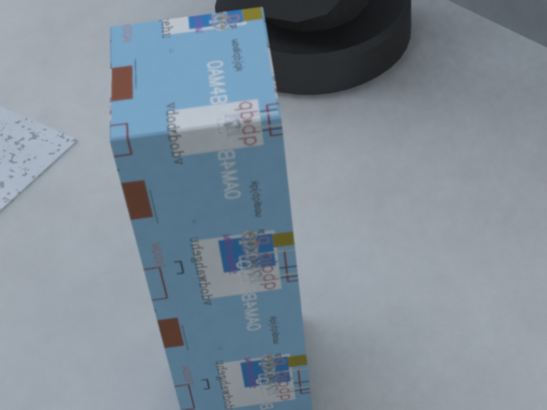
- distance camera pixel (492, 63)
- Roughly 74.1 centimeters.
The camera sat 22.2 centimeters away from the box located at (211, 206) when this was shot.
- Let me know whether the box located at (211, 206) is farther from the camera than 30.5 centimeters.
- No.
